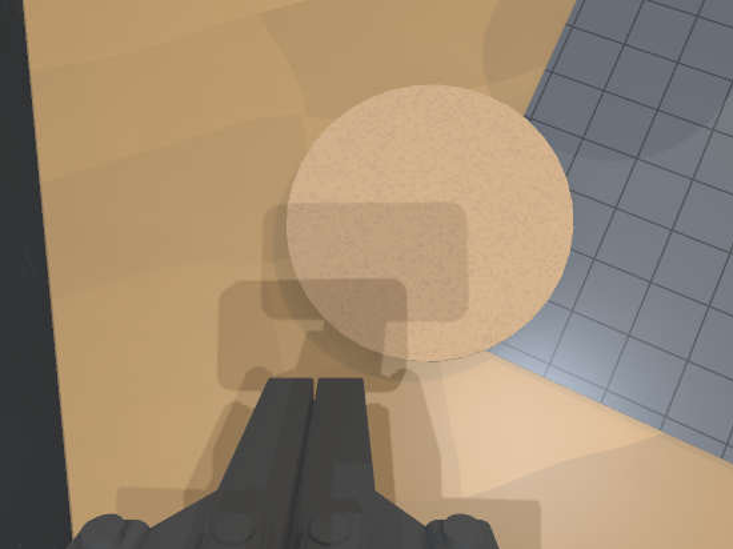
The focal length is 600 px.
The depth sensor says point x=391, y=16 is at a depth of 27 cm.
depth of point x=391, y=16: 27 cm
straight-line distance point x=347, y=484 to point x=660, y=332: 18 cm
